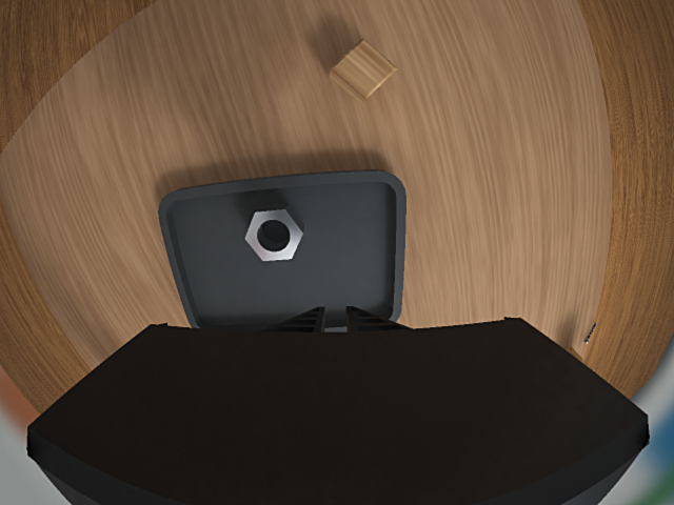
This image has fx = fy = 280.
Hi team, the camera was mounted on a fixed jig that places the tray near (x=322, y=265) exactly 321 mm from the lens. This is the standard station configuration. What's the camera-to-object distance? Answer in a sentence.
The range from the camera to the tray near (x=322, y=265) is 321 mm.
